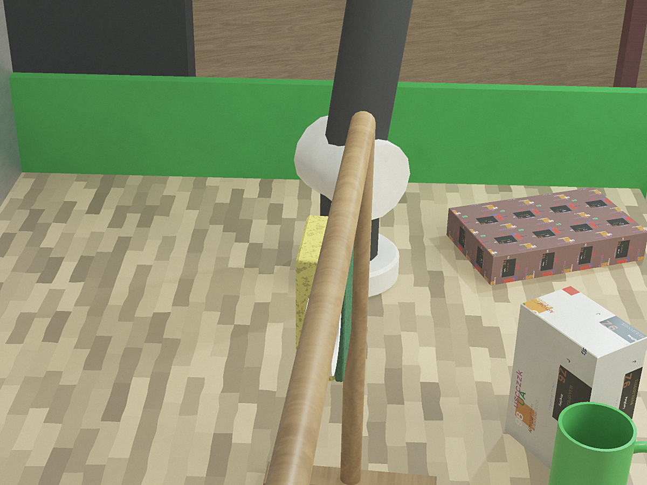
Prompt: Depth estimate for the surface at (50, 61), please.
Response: 245.3 cm

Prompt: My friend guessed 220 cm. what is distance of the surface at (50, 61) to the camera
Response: 245.3 cm

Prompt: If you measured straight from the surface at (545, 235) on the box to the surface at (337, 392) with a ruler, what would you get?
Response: 38.2 cm

